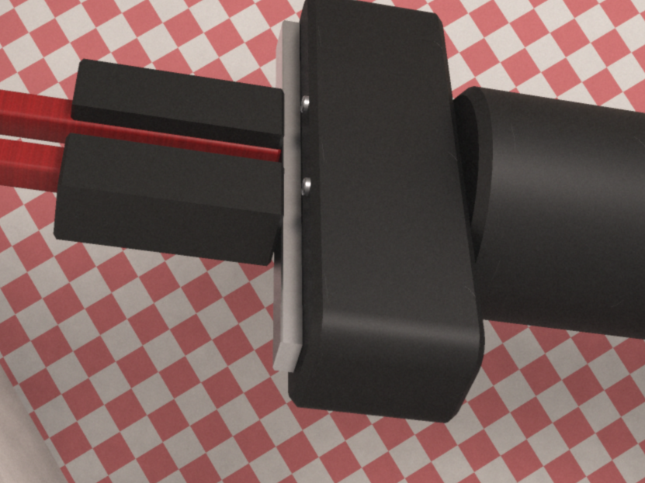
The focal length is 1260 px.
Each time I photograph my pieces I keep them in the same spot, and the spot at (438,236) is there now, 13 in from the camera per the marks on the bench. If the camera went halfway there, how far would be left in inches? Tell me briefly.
That comes to 6.5 in.
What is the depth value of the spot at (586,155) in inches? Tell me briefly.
Along the camera's viewing axis, the spot at (586,155) is 13.5 in out.
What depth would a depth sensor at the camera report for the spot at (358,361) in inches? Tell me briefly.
The spot at (358,361) sits 12.1 in from the camera.
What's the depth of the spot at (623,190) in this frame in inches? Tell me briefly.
Relative to the camera, the spot at (623,190) sits at a depth of 13.5 in.
